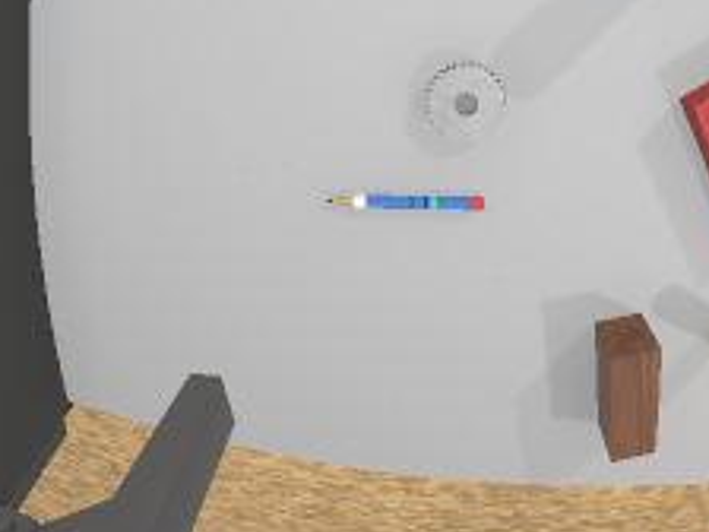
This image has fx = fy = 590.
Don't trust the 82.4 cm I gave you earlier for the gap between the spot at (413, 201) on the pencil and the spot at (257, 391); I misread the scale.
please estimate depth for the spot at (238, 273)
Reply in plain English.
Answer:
The spot at (238, 273) sits about 41.7 cm away.
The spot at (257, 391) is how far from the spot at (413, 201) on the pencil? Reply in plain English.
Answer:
It's about 20.8 cm.
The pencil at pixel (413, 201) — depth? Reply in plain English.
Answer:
Its depth is about 36.6 cm.
